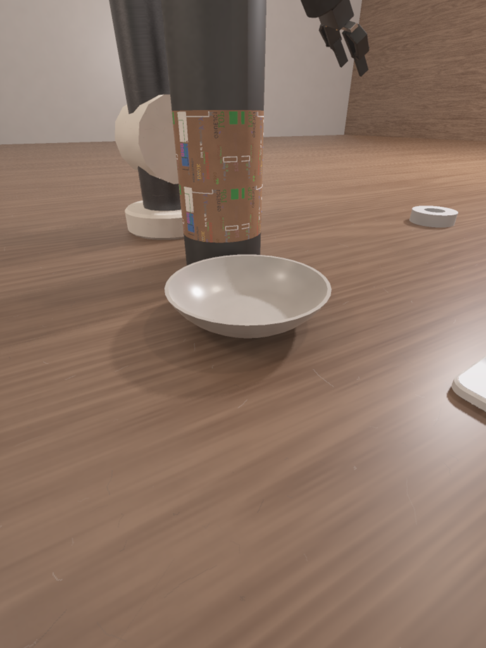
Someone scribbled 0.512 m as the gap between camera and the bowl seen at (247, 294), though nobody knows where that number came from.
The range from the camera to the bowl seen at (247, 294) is 0.323 m.
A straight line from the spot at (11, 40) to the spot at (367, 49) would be 2.839 m long.
